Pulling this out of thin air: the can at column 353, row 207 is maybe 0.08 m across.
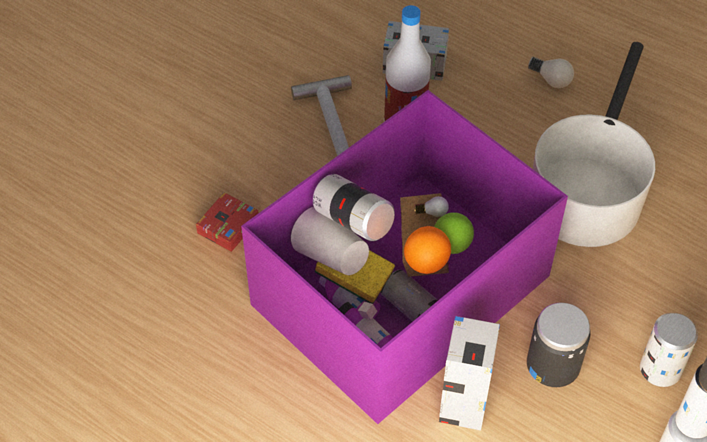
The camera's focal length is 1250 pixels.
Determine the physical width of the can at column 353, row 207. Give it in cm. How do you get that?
Distance ≈ 189.6 cm
Endpoints: (343, 225), (363, 188)
Span in the image = sqrt((363 - 343)^2 + (225 - 188)^2) = 42 px
Actual span = distance * span in the image / focal length = 189.6 * 42 / 1250 = 6.4 cm
